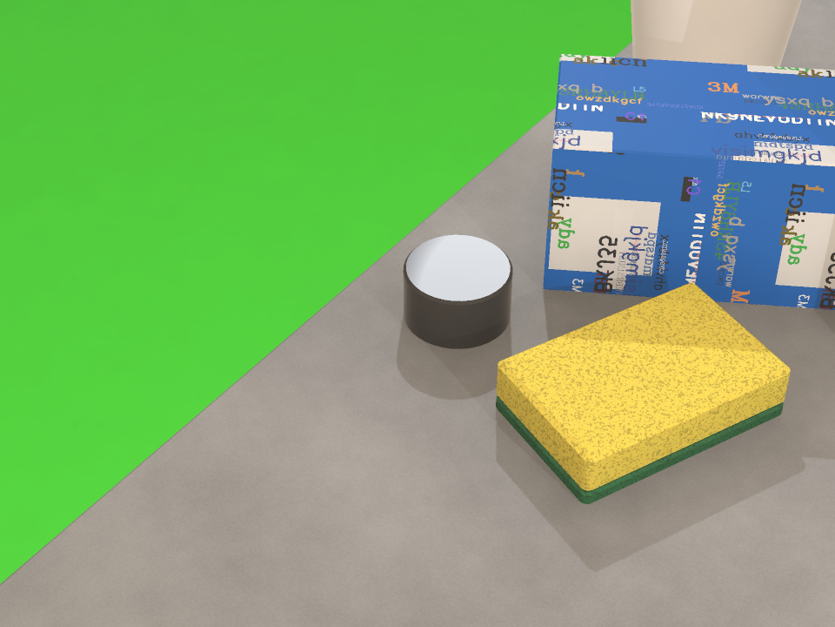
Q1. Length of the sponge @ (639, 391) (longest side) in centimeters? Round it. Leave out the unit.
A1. 9

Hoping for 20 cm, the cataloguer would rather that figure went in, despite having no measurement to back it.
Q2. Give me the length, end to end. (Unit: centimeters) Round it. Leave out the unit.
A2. 9

